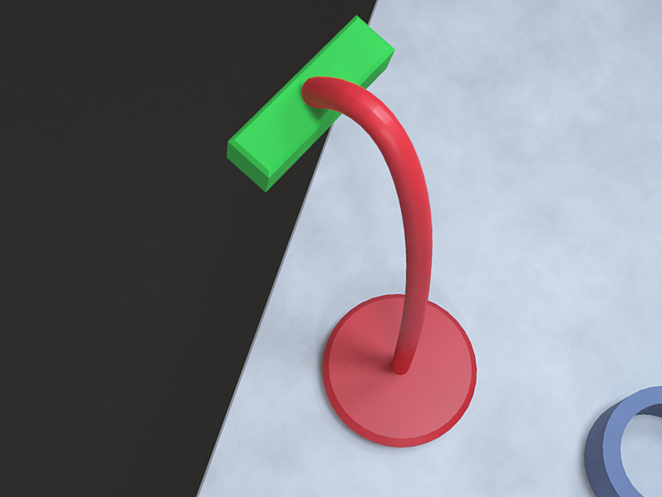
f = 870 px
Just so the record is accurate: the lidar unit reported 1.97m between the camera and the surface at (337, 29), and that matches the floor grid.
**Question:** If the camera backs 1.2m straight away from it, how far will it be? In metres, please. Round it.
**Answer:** 3.17m

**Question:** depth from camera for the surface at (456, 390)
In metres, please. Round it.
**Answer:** approx. 0.72m

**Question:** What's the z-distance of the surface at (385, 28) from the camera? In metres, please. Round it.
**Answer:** approx. 0.87m

